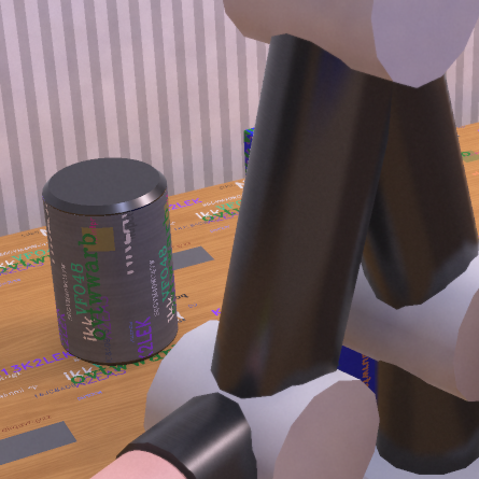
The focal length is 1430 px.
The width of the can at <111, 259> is 7 cm.
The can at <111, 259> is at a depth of 84 cm.
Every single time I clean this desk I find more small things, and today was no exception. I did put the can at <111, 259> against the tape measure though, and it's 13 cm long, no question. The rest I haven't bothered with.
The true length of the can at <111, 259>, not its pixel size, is 13 cm.
